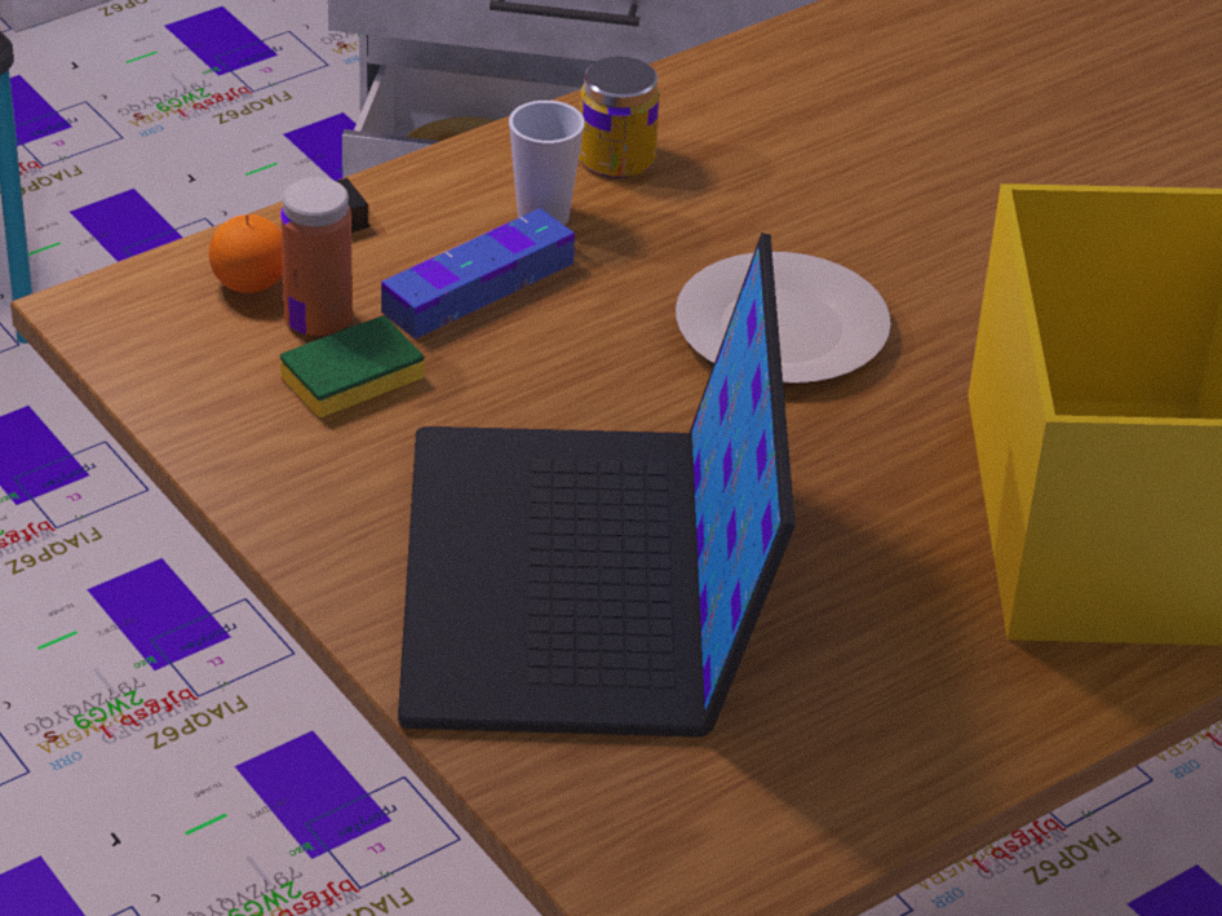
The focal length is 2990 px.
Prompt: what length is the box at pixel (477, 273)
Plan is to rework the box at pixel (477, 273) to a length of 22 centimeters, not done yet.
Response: 19 centimeters

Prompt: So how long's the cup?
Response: 10 centimeters

